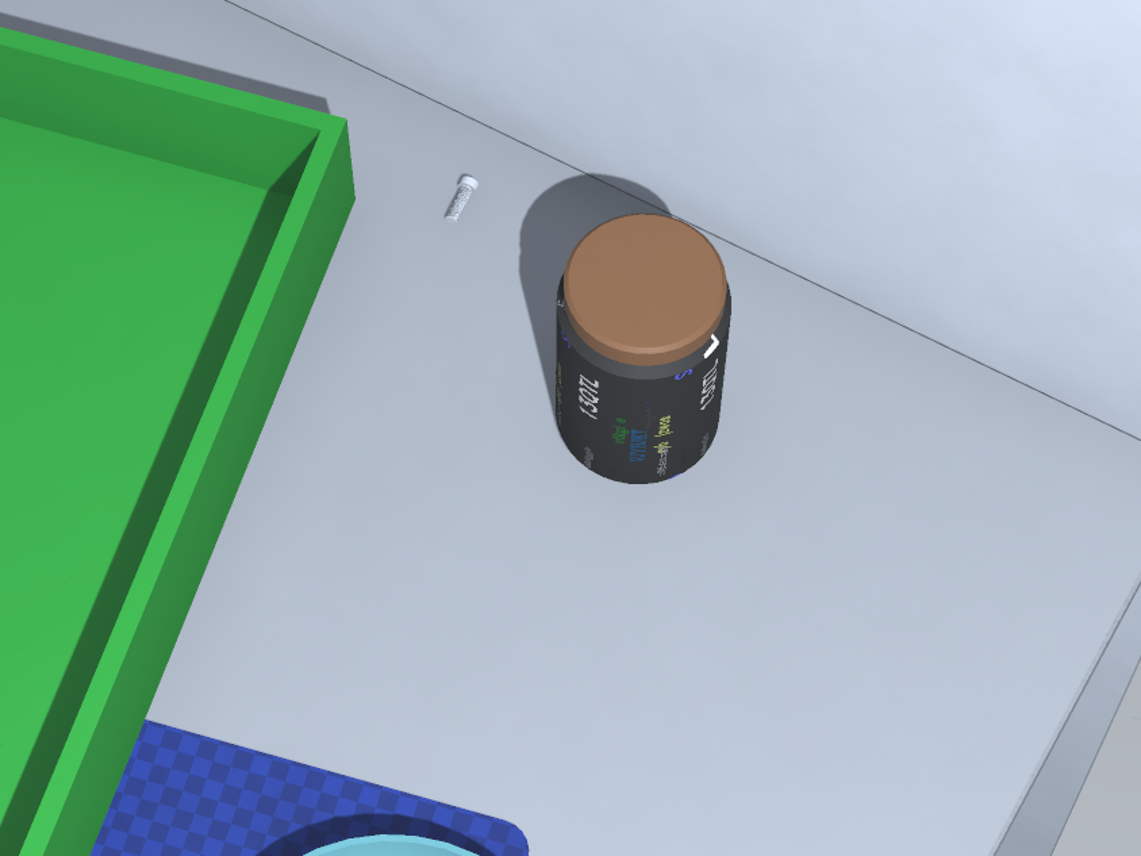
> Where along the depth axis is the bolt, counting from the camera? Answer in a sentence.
The distance from the camera to the bolt is 1.48 meters.
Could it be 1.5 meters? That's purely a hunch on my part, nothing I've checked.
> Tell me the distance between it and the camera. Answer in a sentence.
The bolt has a depth from the camera of 1.48 meters.
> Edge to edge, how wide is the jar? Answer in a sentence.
The physical width of the jar comes out to 0.08 meters.
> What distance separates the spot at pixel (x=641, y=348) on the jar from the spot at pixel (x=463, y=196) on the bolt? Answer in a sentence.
A string stretched from the spot at pixel (x=641, y=348) on the jar to the spot at pixel (x=463, y=196) on the bolt would measure 0.21 meters.
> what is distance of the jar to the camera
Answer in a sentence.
The camera is separated from the jar by 1.29 meters.
